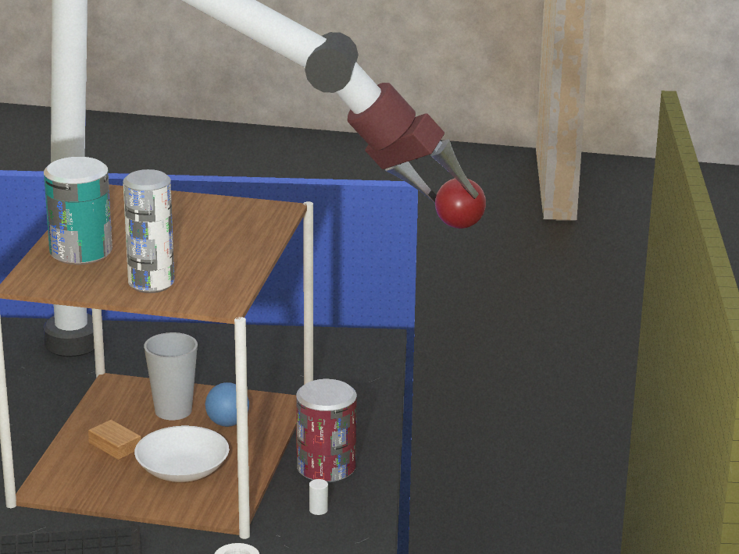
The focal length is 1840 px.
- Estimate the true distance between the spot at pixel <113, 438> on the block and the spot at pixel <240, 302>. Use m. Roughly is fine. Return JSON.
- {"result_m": 0.3}
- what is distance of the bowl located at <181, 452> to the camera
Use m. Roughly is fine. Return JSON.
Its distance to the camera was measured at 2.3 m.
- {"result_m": 2.3}
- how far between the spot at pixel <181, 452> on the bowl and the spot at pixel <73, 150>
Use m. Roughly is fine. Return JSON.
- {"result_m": 0.4}
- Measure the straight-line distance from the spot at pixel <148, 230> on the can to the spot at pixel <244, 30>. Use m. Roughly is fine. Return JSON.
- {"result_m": 0.4}
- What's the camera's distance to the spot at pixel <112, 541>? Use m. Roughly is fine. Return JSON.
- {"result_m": 2.1}
